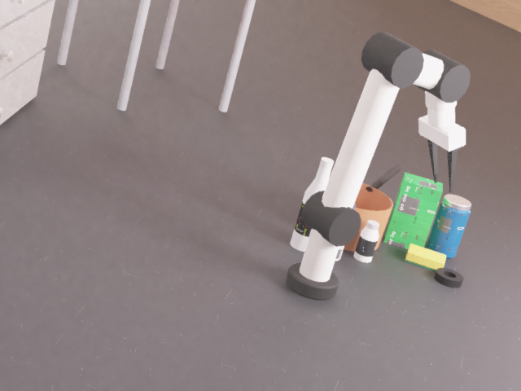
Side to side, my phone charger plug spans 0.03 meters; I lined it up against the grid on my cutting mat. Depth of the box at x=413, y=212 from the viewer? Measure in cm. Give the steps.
Actual size ≈ 10.1 cm
Edges: (394, 206), (432, 219)
Size in pixels = sqrt((432 - 394)^2 + (219 - 206)^2) = 40 px
Focal length ≈ 1170 px
Distance = focal length * actual size / size in pixels = 1170 * 10.1 / 40 = 295.4 cm
